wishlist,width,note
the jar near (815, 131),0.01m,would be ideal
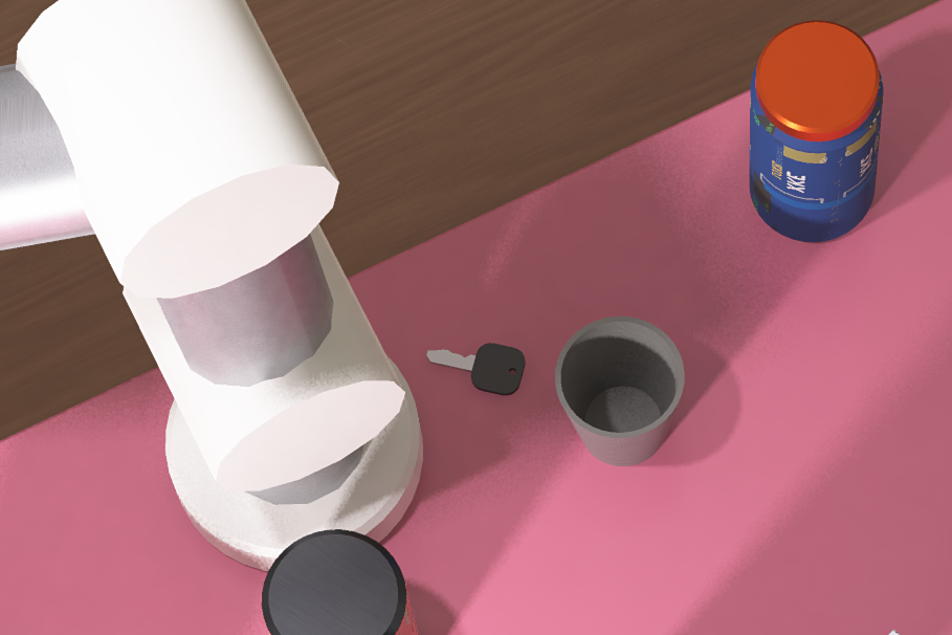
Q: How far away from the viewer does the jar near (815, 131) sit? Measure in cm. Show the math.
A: Actual span ≈ 6.8 cm
Endpoints: (750, 127), (878, 135)
Span in the image = √((878 − 750)² + (135 − 127)²) = 128 px
Focal length ≈ 4090 px
Depth = focal length × actual span / span in the image = 4090 × 6.8 / 128 = 217.3 cm
